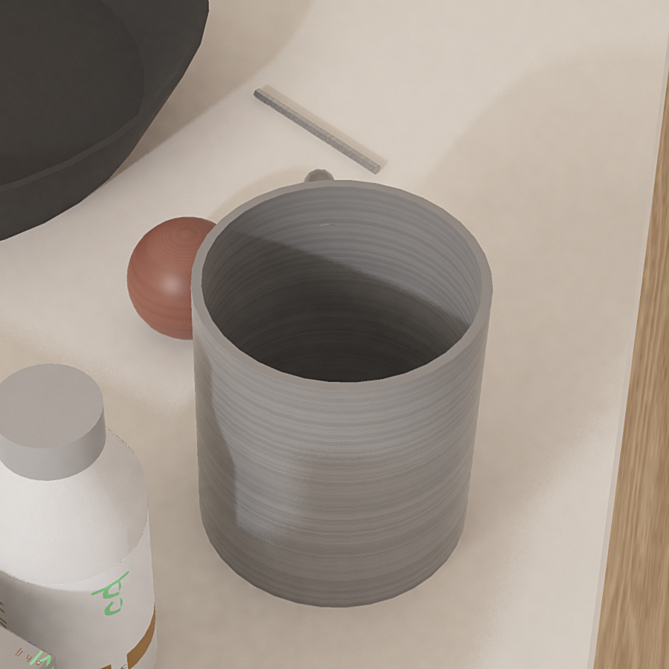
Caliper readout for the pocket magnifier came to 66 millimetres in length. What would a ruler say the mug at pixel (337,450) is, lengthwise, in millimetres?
131 millimetres.
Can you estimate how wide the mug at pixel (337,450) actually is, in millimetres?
84 millimetres.
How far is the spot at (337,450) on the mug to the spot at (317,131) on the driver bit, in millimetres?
236 millimetres.
